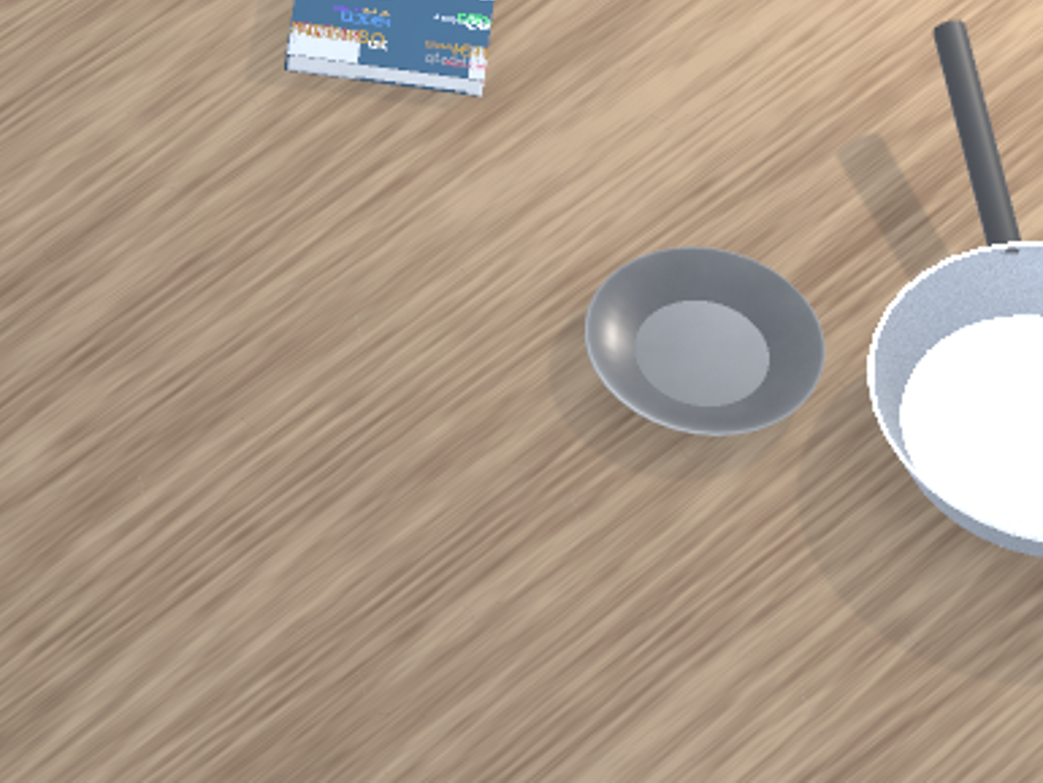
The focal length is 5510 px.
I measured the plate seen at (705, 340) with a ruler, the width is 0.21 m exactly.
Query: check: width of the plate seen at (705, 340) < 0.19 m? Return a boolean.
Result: False
